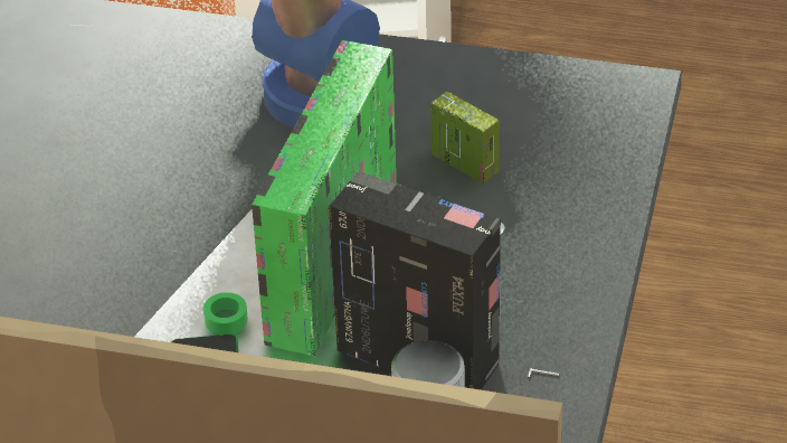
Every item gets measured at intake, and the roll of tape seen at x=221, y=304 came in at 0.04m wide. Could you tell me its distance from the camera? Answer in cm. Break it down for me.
Physical span = 4.0 cm (as stated)
Opposite edges: (204, 313), (246, 313)
Span in pixels = 246 − 204 = 42 px
Focal length ≈ 2280 px
Depth = focal length × physical span / span in pixels = 2280 × 4.0 / 42 = 217.1 cm
